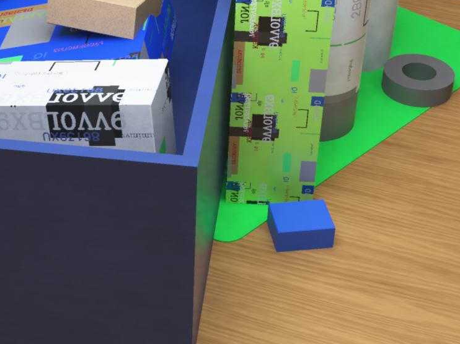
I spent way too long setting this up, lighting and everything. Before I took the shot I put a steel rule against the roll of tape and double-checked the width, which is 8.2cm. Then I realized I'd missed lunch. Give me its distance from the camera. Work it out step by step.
True span = 8.2 cm (as stated)
Edge pixels: (382, 74), (452, 86)
Span in the image = √((452 - 382)² + (86 - 74)²) = 71 px
Focal length ≈ 1010 px
Depth = focal length · true span / span in the image = 1010 · 8.2 / 71 = 116.6 cm
